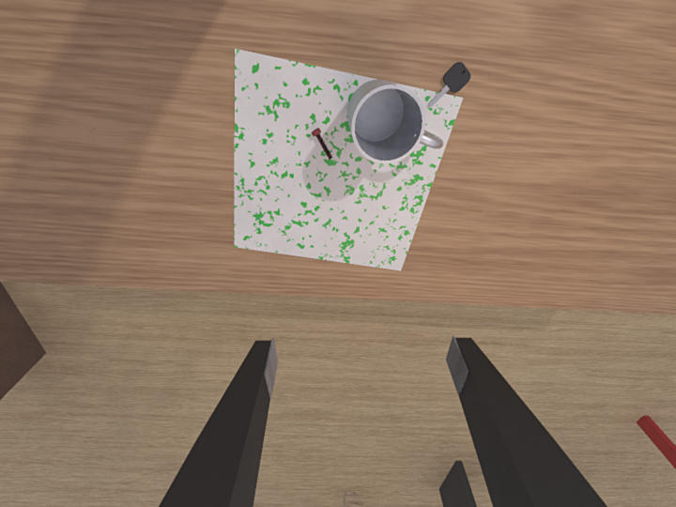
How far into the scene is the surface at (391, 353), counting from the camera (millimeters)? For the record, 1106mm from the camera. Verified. 1106
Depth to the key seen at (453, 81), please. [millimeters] 253
